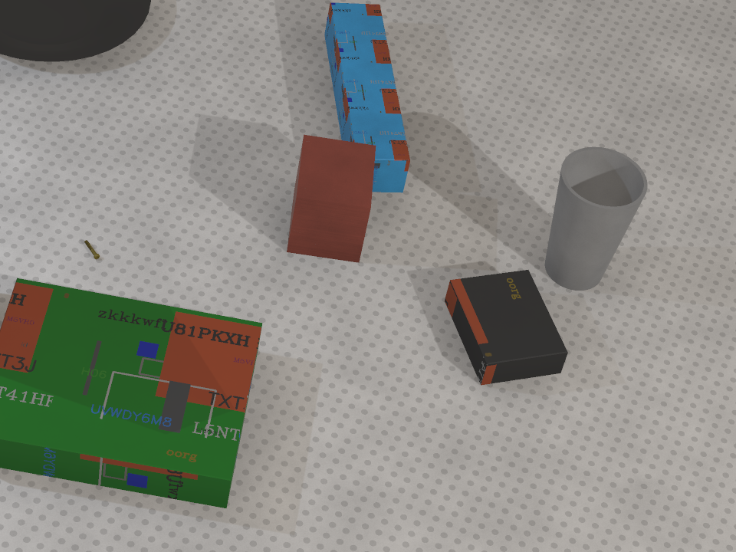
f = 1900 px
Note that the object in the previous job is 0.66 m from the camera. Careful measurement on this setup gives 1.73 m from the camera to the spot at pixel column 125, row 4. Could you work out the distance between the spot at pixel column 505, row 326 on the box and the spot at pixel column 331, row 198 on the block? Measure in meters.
0.17 m
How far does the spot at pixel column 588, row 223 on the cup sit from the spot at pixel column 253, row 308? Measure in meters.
I get 0.28 m.
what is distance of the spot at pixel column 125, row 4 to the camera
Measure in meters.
Depth: 1.73 m.
